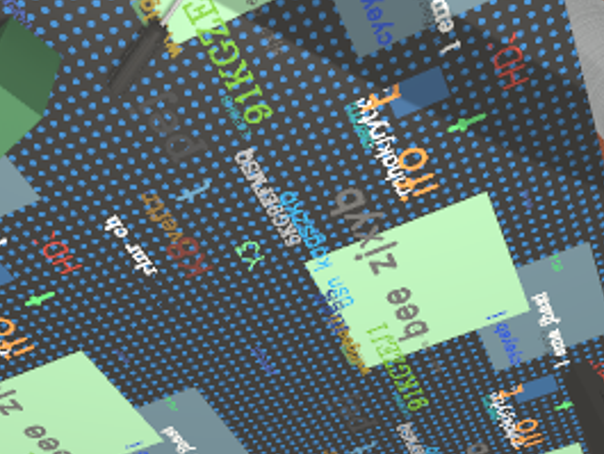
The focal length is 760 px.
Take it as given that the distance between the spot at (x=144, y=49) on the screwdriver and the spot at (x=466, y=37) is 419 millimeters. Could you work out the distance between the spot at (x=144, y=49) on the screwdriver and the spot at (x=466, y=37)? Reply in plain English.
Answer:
The stated value is 419 millimeters.
